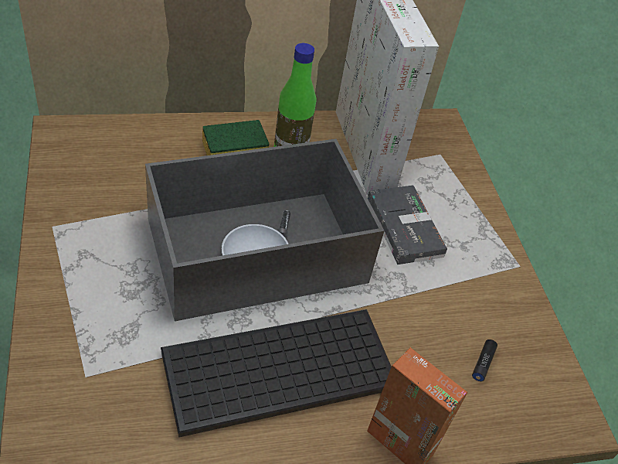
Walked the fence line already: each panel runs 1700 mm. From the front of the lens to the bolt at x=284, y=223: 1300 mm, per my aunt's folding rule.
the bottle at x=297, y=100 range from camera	1301 mm
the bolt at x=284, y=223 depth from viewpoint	1300 mm
